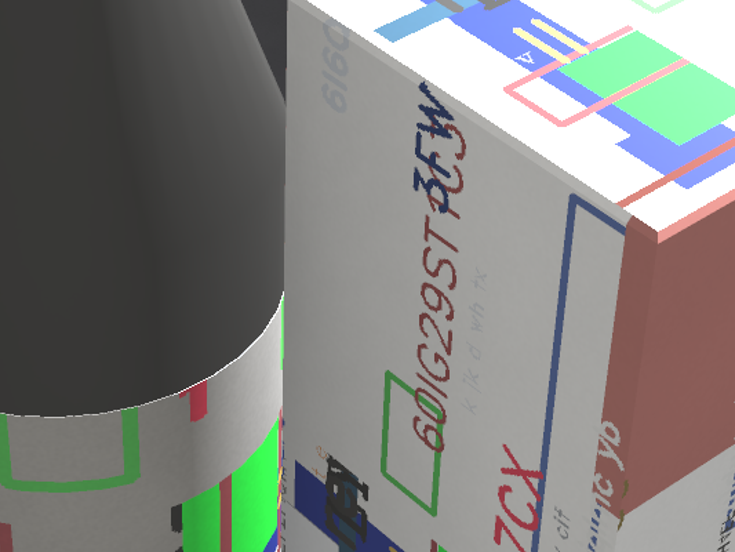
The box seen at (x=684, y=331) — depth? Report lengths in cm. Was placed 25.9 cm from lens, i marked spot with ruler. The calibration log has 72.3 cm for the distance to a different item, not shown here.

25.9

